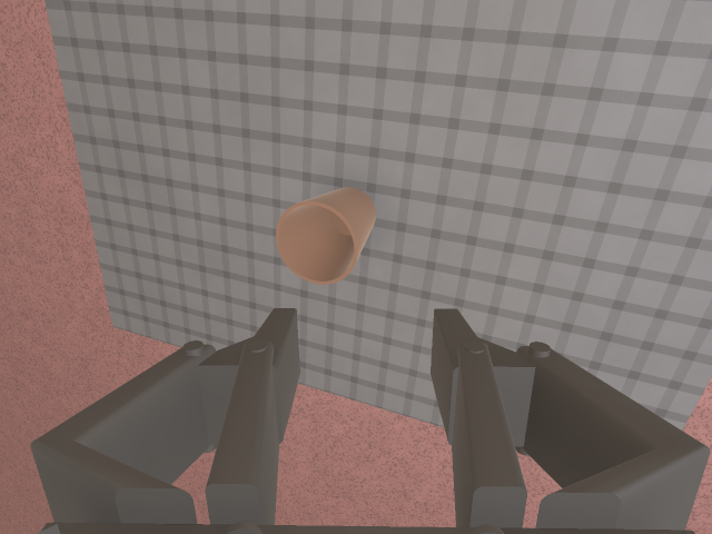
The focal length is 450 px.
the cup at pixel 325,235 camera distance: 42.8 cm
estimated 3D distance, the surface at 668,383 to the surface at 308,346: 35.5 cm
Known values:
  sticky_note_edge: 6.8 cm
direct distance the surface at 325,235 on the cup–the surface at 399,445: 131.3 cm
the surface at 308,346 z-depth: 52.3 cm
